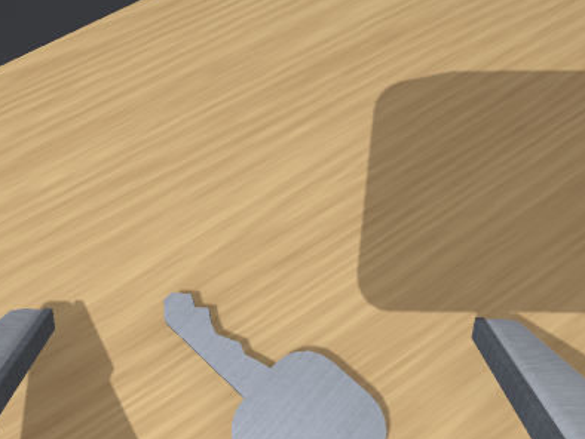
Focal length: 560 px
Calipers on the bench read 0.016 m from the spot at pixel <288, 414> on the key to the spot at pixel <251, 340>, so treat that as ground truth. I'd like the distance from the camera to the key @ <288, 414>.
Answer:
Around 0.098 m
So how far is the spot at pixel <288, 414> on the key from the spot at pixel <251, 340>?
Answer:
0.016 m
